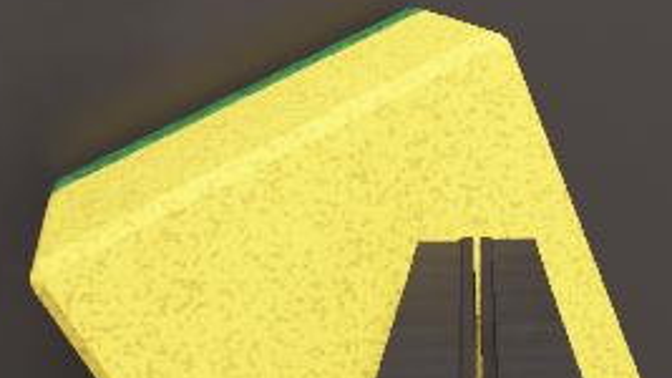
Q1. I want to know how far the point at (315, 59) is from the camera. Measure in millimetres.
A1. 157 millimetres

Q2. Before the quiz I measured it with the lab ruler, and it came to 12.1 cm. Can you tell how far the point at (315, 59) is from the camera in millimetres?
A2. 121 millimetres

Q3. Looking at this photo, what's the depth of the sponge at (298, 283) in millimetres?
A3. 100 millimetres

